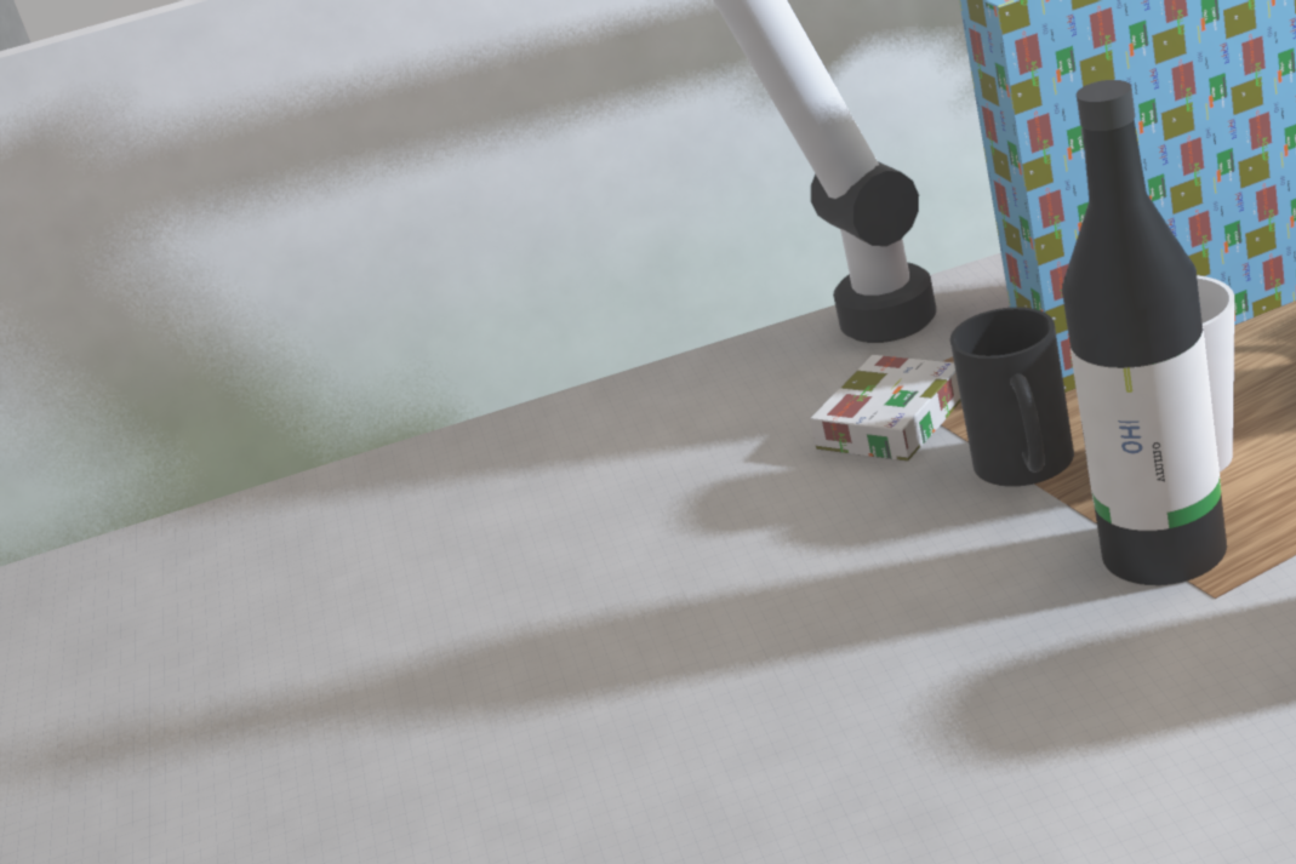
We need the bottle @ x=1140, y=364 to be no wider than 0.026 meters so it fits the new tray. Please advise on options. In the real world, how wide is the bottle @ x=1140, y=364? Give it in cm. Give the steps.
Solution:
Distance from the camera ≈ 114.4 cm
Edges: (1070, 340), (1201, 325)
Apparent span = √((1201 − 1070)² + (340 − 325)²) = 132 px
Focal length ≈ 2020 px
Real span = distance from the camera × apparent span / focal length = 114.4 × 132 / 2020 = 7.5 cm
